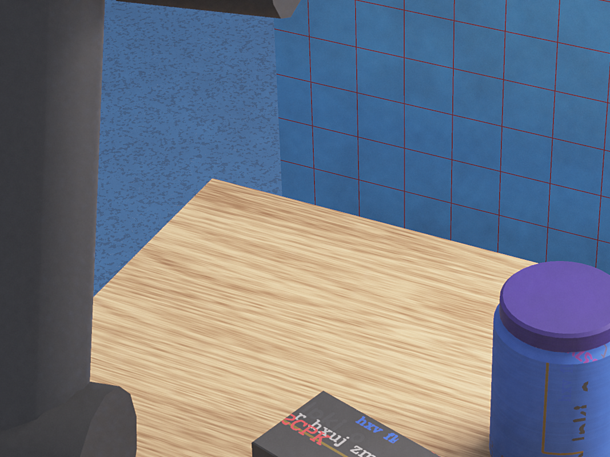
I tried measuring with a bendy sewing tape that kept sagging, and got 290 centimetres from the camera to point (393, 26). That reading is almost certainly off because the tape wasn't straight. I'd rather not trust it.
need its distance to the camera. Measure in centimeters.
Approximately 153.8 centimetres.
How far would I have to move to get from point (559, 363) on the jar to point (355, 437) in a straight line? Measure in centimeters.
Roughly 13.6 centimetres in a straight line.
